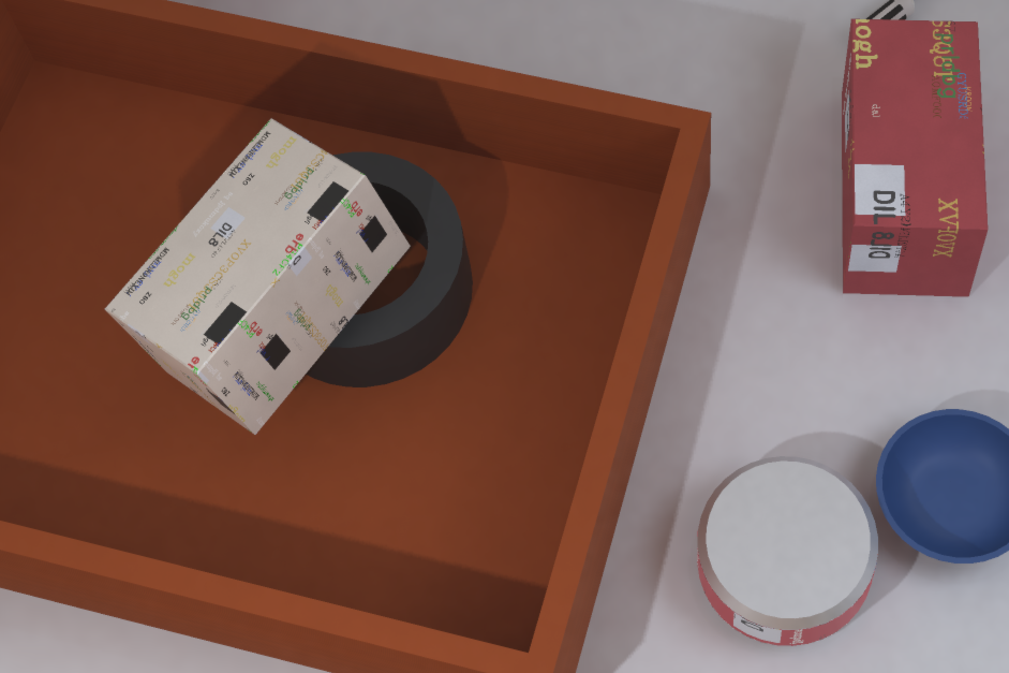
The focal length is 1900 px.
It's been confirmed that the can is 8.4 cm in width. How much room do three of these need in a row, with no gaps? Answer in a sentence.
Going by the figure you gave, it's 25.2 cm.

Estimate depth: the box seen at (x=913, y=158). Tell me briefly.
94.2 cm from the camera.

